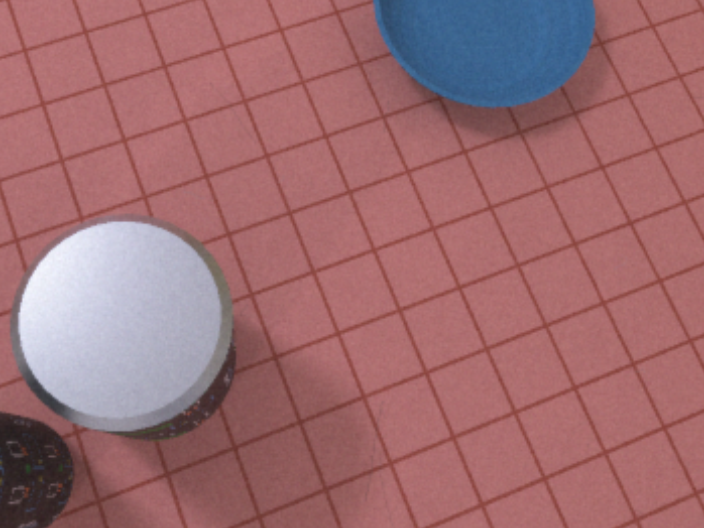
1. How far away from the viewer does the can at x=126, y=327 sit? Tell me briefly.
Depth: 0.25 meters.
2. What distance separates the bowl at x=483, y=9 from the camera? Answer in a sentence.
It's roughly 0.42 meters from the lens.
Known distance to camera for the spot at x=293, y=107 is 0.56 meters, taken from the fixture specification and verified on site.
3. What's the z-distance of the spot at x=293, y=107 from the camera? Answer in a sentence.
You said it's 0.56 meters.
